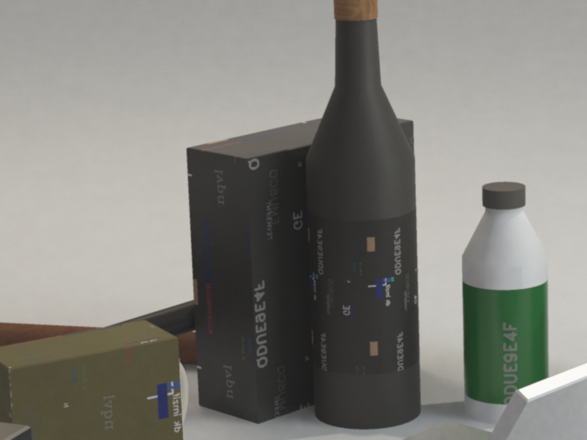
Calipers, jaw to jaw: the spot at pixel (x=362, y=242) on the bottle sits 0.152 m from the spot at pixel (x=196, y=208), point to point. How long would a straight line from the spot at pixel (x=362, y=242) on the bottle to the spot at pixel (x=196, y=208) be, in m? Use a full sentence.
From the spot at pixel (x=362, y=242) on the bottle to the spot at pixel (x=196, y=208) it is 0.152 m.
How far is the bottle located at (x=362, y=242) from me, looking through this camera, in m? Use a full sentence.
The camera is separated from the bottle located at (x=362, y=242) by 1.708 m.
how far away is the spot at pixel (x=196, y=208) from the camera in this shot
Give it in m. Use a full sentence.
The spot at pixel (x=196, y=208) sits 1.772 m from the camera.
